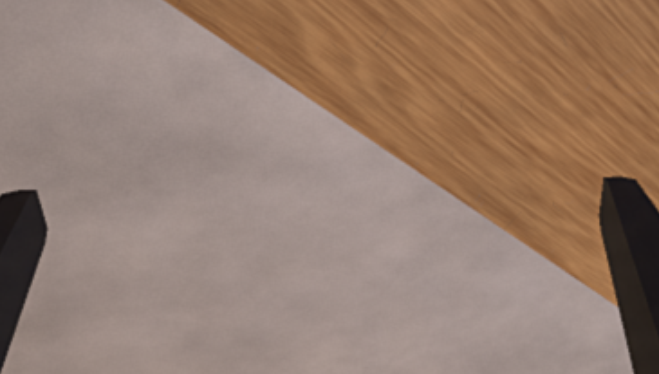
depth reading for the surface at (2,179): 35 centimeters.
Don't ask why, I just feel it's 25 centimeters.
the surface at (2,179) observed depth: 35 centimeters.
